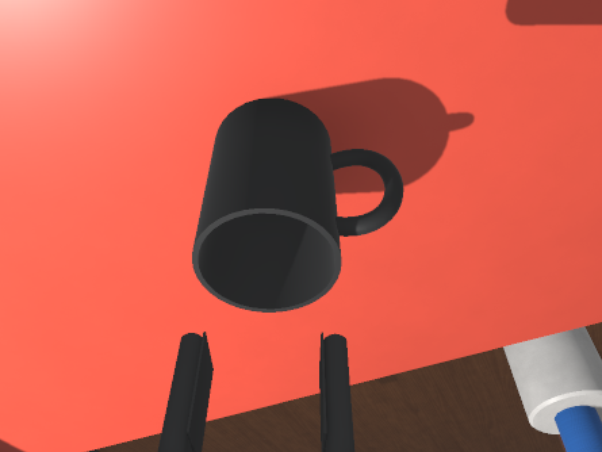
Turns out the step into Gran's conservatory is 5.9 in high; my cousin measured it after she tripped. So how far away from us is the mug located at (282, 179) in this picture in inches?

9.7

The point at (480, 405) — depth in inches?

94.9

